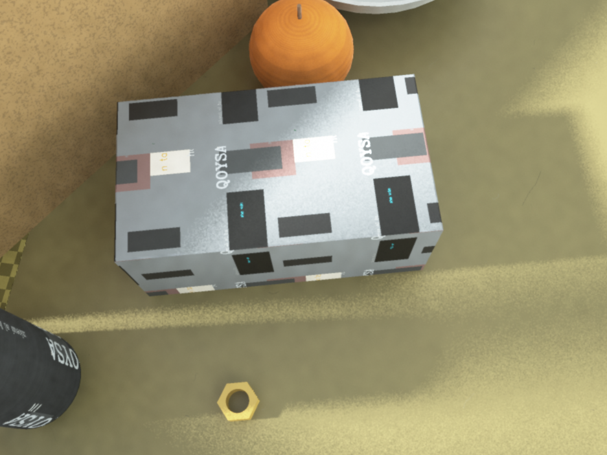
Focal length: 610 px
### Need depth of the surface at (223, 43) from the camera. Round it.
about 41 centimetres

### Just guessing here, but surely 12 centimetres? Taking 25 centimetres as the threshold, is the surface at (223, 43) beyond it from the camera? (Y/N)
Y

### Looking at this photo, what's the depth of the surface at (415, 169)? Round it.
about 31 centimetres

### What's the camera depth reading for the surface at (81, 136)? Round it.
about 36 centimetres

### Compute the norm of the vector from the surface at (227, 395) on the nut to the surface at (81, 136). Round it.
about 17 centimetres

